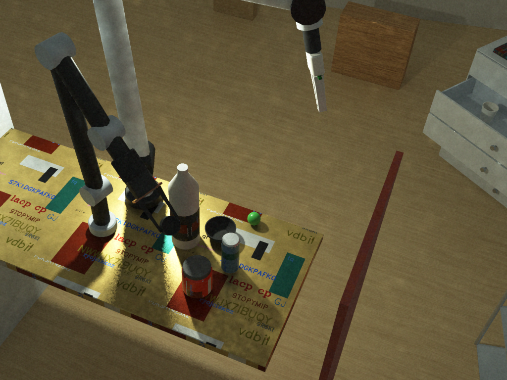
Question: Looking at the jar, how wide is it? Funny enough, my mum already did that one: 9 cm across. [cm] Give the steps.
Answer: Real span: about 9.0 cm (your figure)
So the width is 9.0 cm.
